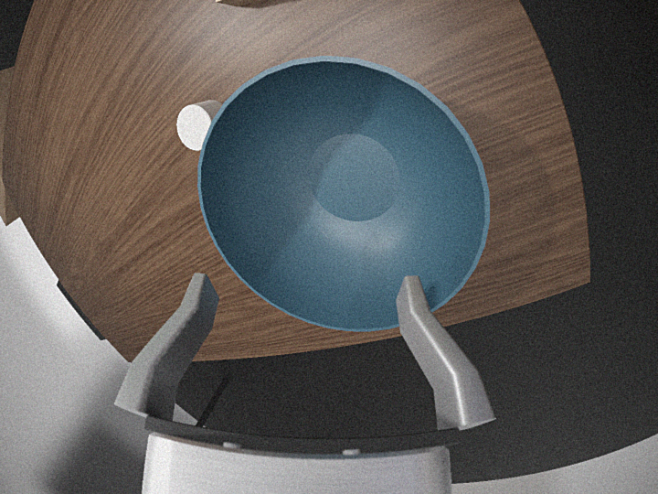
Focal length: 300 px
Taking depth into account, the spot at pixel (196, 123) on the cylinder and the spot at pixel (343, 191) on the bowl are 14 cm apart.
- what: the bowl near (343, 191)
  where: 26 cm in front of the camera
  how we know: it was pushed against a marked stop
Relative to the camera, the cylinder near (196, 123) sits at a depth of 23 cm.
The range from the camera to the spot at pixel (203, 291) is 12 cm.
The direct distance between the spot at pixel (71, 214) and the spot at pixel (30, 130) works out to 22 cm.
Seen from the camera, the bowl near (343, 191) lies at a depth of 26 cm.
